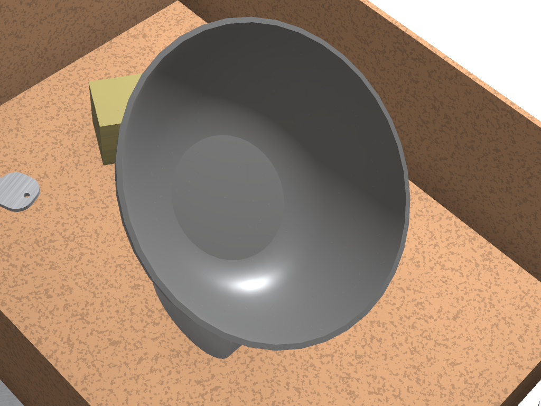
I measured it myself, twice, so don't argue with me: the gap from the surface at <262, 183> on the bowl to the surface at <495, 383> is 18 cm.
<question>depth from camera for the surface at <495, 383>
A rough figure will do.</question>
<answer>54 cm.</answer>
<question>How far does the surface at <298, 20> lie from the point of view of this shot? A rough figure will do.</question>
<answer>62 cm.</answer>
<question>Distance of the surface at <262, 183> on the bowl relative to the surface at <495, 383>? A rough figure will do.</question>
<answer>18 cm.</answer>
